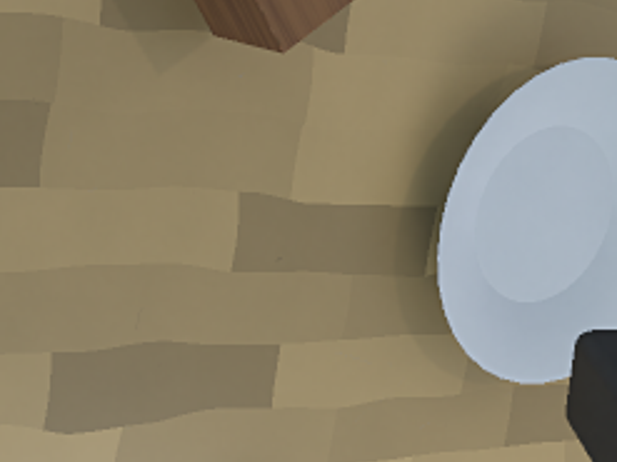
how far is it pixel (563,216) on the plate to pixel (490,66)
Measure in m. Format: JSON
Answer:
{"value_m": 0.081}
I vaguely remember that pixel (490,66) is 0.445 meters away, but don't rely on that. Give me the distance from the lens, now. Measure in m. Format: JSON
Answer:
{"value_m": 0.413}
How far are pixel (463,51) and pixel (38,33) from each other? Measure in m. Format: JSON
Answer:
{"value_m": 0.176}
